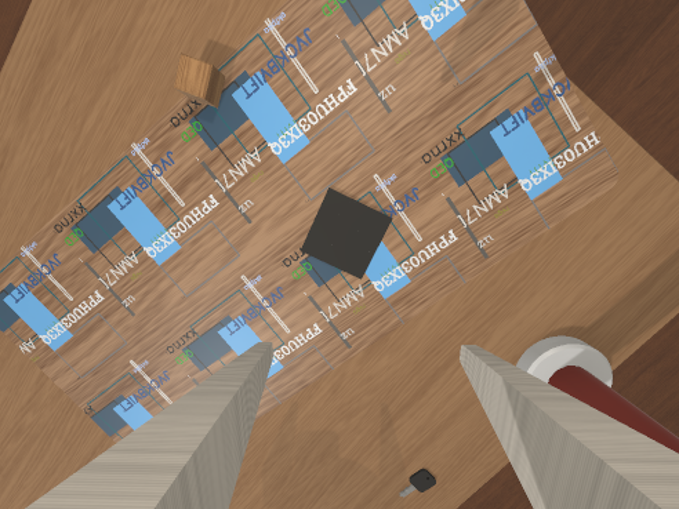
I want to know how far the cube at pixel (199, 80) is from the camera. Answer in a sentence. Seen from the camera, the cube at pixel (199, 80) lies at a depth of 244 millimeters.
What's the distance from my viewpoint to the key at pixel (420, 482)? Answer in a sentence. In camera coordinates, the key at pixel (420, 482) has a depth of 350 millimeters.
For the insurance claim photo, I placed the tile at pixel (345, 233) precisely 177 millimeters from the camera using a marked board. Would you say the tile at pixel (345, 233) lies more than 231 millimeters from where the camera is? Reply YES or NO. NO.
